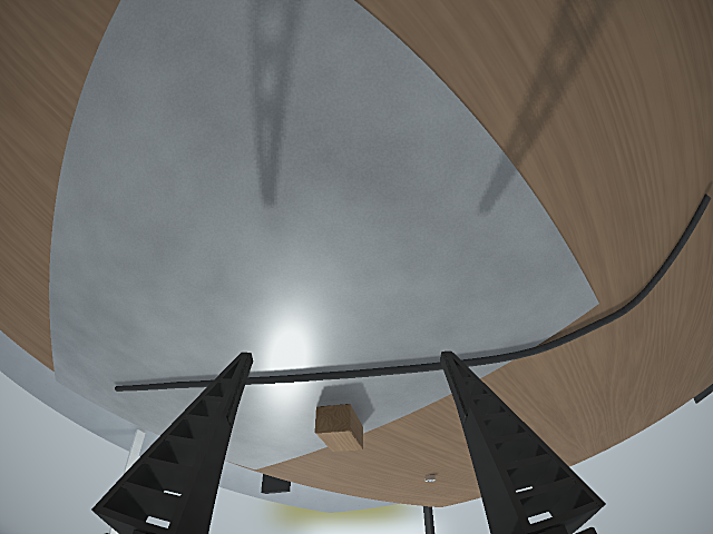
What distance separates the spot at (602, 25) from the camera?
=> 0.07 meters
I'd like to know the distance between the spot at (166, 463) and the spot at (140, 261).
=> 0.1 meters
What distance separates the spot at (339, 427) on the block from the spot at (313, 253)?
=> 0.13 meters
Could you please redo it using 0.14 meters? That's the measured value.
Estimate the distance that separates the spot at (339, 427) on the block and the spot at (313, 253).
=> 0.14 meters
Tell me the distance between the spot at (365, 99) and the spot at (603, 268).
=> 0.15 meters
